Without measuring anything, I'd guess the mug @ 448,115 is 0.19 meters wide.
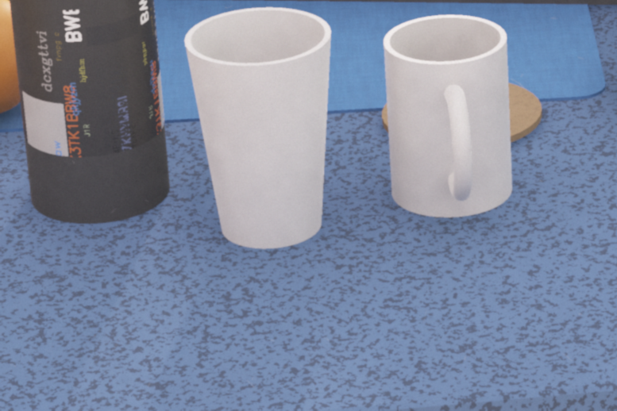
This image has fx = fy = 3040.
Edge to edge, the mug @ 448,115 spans 0.06 meters.
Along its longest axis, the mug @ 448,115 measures 0.11 meters.
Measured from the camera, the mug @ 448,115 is 1.6 meters away.
